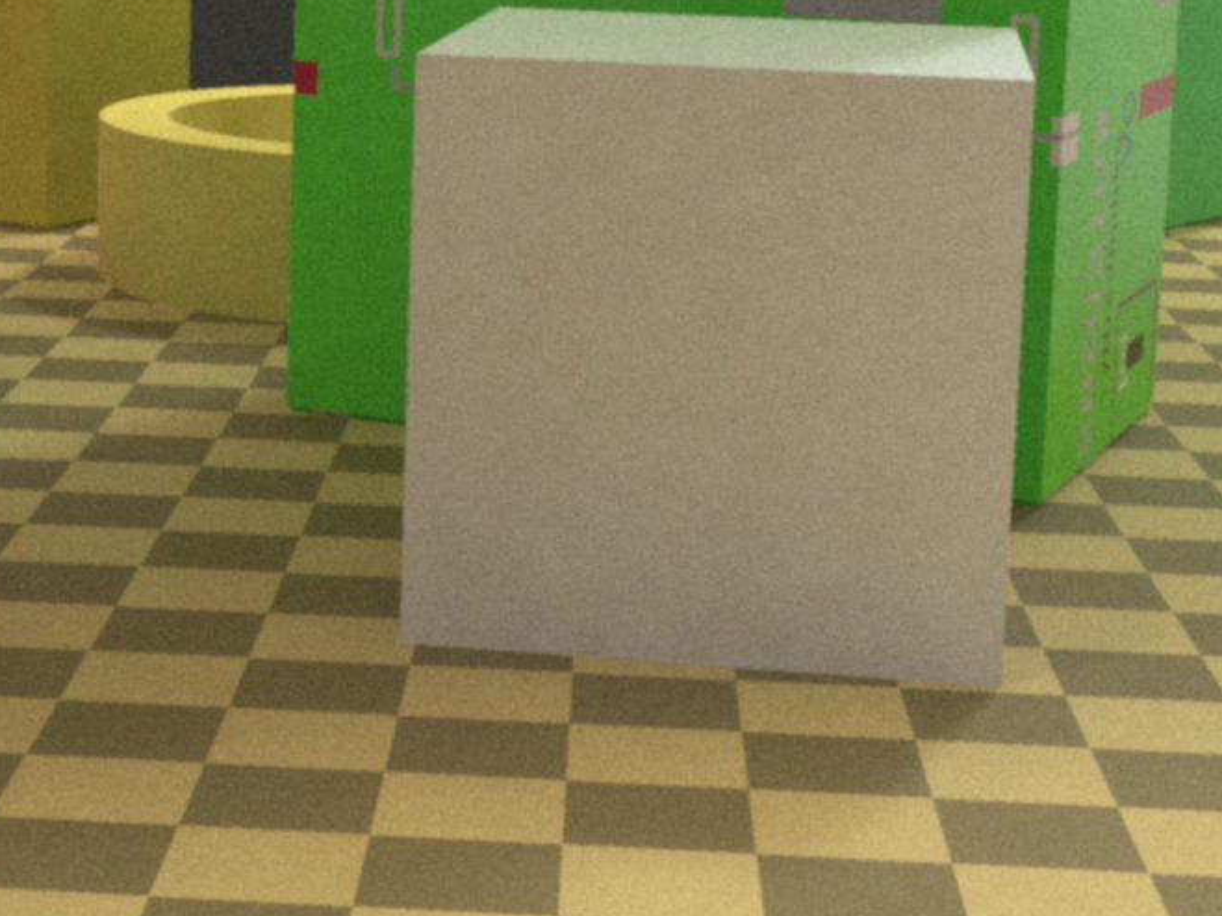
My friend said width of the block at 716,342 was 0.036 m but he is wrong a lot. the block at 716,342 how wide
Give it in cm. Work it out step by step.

Distance from the camera ≈ 26.8 cm
Edges: (407, 331), (1019, 358)
Size in the image = √((1019 − 407)² + (358 − 331)²) = 613 px
Focal length ≈ 3040 px
Real size = distance from the camera × size in the image / focal length = 26.8 × 613 / 3040 = 5.4 cm
